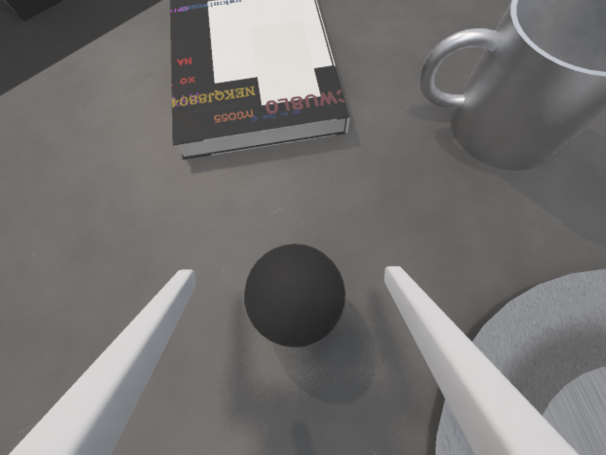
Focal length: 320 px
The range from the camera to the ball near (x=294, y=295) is 0.155 m.
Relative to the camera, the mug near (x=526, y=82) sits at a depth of 0.182 m.
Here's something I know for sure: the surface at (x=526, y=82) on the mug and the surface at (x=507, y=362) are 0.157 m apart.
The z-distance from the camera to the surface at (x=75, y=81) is 0.288 m.
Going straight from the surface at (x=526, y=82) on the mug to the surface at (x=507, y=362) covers 0.157 m.
